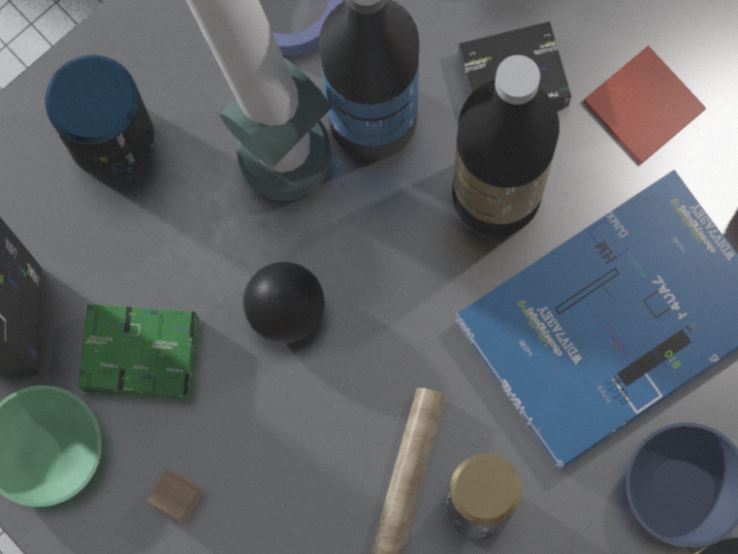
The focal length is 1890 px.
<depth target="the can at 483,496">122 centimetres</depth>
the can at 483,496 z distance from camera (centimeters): 122
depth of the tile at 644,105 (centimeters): 139
